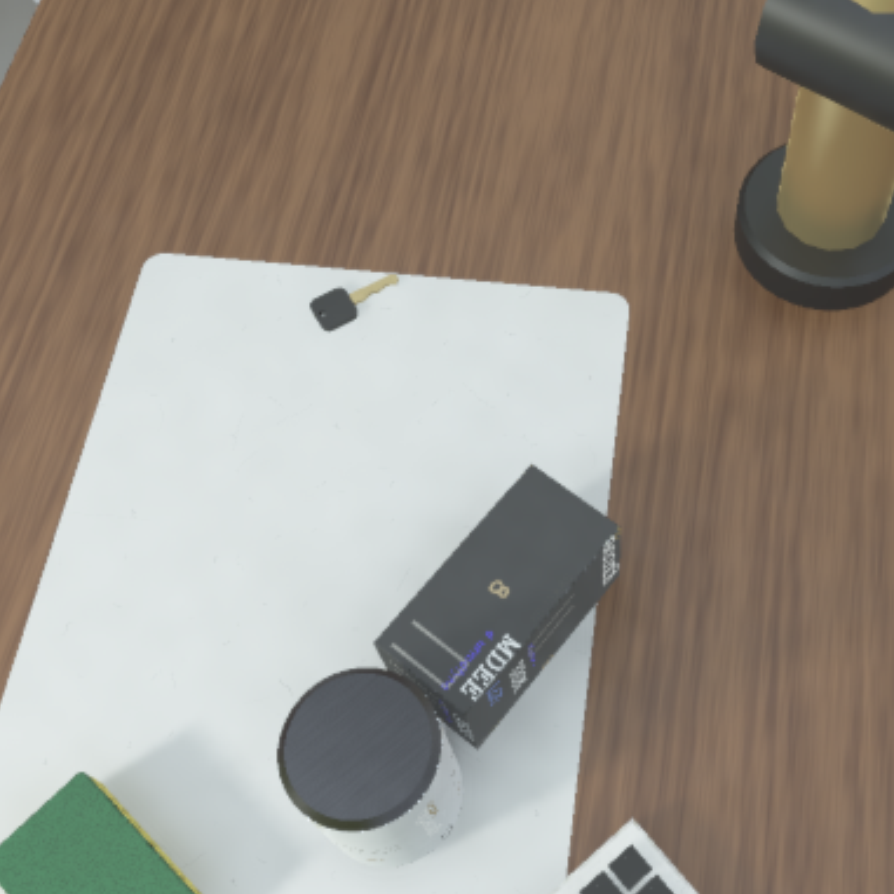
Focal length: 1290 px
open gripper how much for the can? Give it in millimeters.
About 72 millimetres across.
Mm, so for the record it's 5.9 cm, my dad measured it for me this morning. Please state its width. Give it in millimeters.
59 millimetres, as you mentioned.
